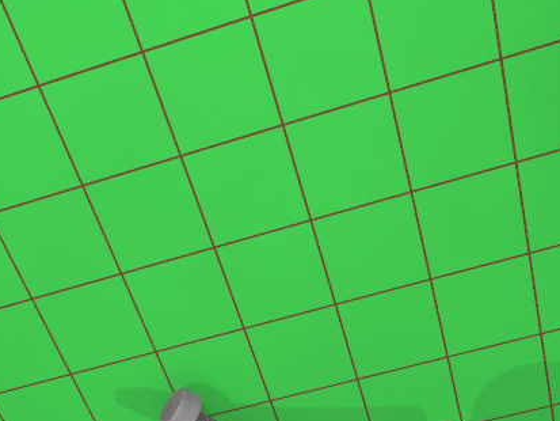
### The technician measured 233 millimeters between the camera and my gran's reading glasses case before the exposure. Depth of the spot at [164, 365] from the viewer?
~127 millimeters

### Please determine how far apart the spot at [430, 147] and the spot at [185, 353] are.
~65 millimeters

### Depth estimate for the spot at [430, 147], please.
~112 millimeters

